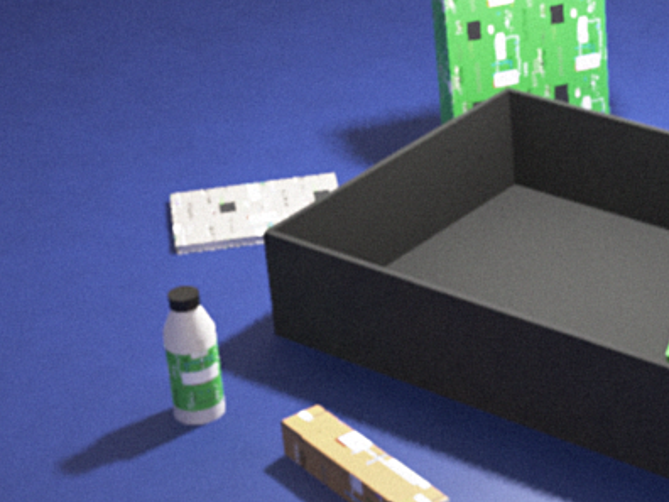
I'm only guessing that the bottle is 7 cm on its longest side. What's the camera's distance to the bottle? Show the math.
Physical size ≈ 13.9 cm
Opposite edges: (182, 285), (201, 423)
Size in the image = √((201 − 182)² + (423 − 285)²) = 139 px
Focal length ≈ 2500 px
Distance from the camera = focal length × physical size ÷ size in the image = 2500 × 13.9 ÷ 139 = 250.0 cm
